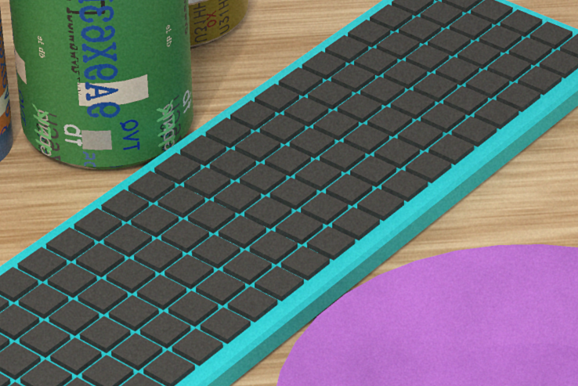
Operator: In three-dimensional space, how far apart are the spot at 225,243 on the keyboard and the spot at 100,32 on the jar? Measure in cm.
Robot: 11.8 cm
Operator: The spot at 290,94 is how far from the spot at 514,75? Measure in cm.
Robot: 11.5 cm
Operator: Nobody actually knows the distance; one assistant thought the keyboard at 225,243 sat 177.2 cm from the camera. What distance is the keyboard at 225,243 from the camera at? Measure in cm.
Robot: 112.8 cm
